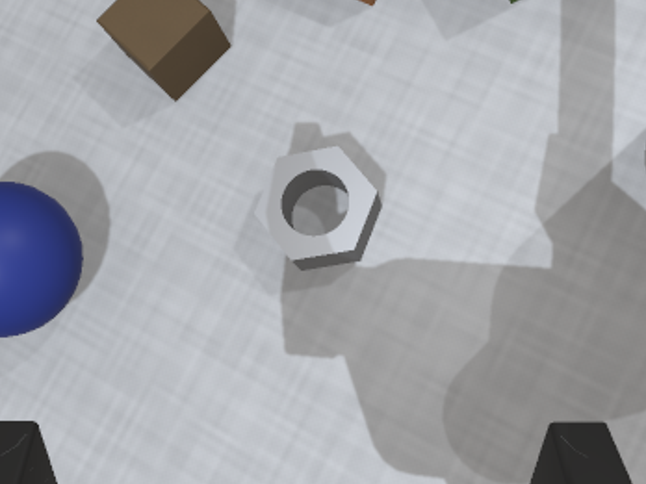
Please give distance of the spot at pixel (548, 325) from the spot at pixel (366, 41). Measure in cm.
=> 12.8 cm
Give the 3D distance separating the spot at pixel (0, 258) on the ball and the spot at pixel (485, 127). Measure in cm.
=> 17.8 cm
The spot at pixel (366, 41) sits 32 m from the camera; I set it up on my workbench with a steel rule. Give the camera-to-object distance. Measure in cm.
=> Roughly 32 cm. The 32 m figure must have the wrong number or unit.
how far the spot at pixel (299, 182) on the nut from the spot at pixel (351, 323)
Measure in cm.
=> 5.5 cm
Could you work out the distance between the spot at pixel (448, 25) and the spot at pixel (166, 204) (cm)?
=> 13 cm
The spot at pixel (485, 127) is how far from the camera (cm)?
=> 30.6 cm
